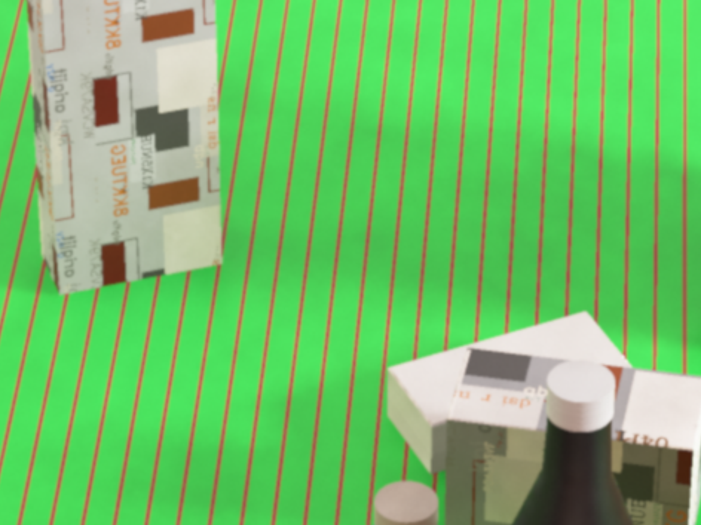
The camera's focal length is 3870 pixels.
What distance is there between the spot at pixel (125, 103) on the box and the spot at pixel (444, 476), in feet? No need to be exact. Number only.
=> 1
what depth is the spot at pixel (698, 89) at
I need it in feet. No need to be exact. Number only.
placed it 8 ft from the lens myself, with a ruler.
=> 8
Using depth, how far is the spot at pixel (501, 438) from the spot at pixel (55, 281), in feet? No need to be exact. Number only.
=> 1
